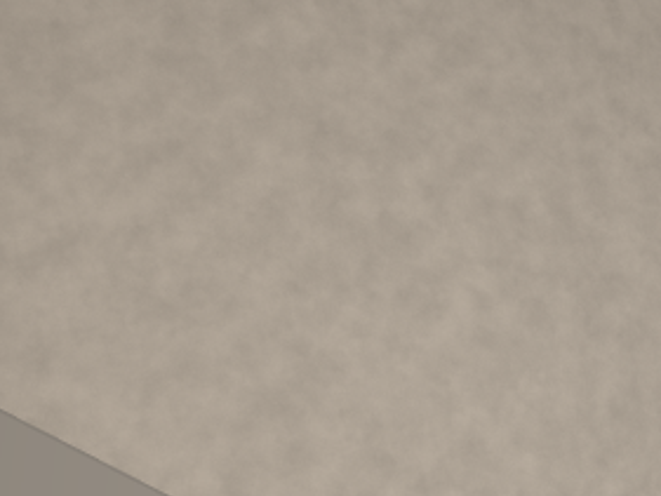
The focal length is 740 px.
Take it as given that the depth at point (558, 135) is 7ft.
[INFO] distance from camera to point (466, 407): 5.9ft
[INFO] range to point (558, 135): 7ft
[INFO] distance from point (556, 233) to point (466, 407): 1.8ft
